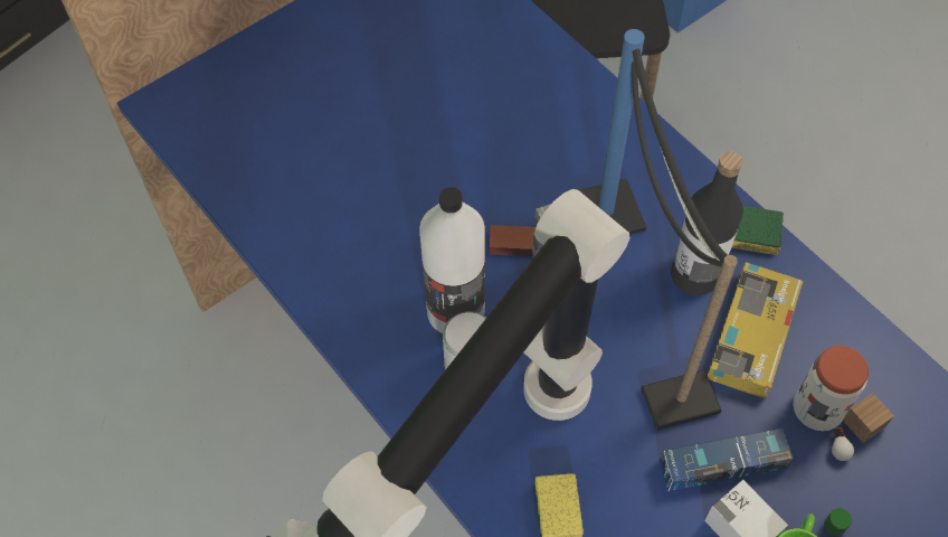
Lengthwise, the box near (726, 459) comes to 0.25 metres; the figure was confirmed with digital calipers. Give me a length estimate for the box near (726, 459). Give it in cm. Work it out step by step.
Physical size ≈ 25.0 cm, as given
Answer: 25.0 cm
